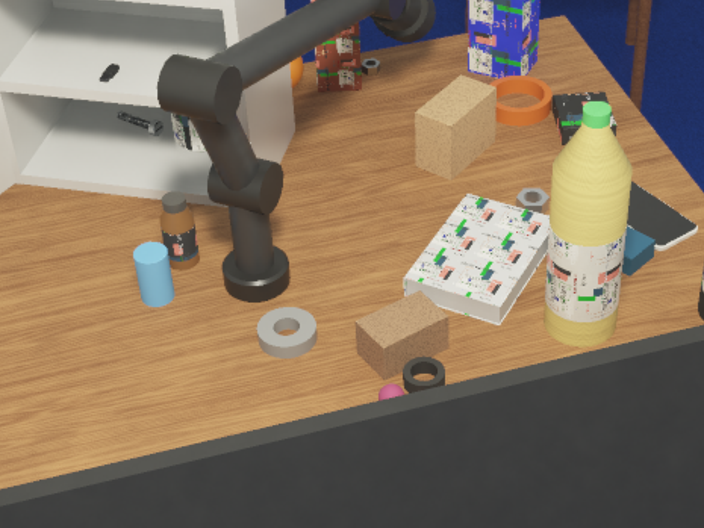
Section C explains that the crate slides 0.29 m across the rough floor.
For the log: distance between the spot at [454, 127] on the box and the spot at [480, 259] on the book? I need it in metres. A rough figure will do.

0.2 m.

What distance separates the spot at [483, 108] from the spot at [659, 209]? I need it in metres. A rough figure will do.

0.3 m.

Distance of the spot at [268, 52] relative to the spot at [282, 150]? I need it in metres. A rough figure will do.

0.4 m.

